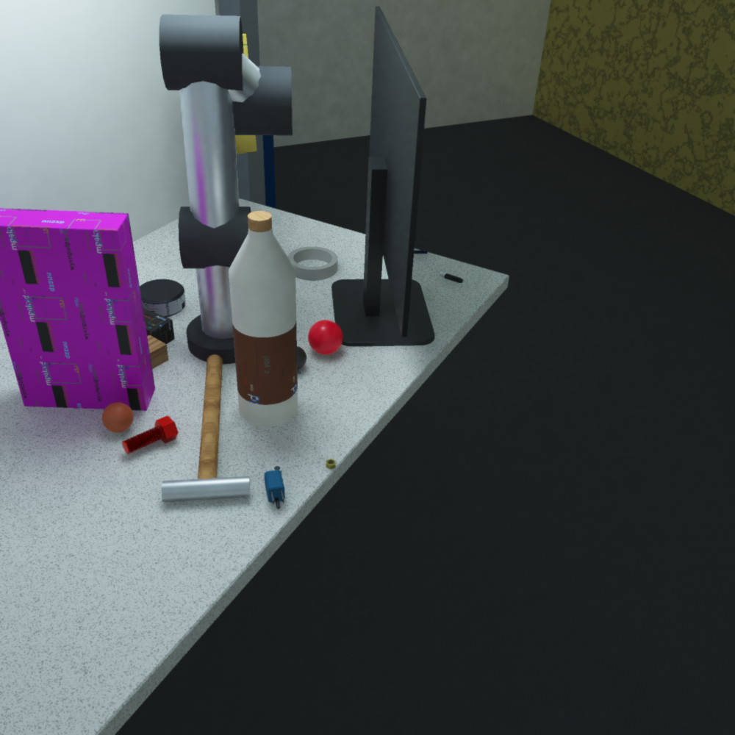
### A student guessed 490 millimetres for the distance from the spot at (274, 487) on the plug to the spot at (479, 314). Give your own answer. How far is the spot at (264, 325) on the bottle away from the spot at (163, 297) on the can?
Straight line: 392 millimetres.

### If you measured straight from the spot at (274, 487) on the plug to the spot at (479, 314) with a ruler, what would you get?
approx 611 millimetres

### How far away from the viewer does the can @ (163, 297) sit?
I'd say 1336 millimetres.

